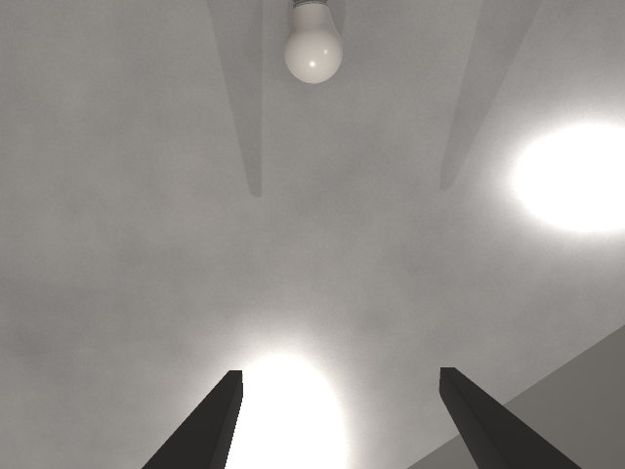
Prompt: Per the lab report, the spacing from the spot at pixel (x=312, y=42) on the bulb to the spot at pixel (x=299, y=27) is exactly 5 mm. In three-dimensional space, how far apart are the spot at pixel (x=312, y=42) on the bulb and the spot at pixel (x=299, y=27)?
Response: 5 mm

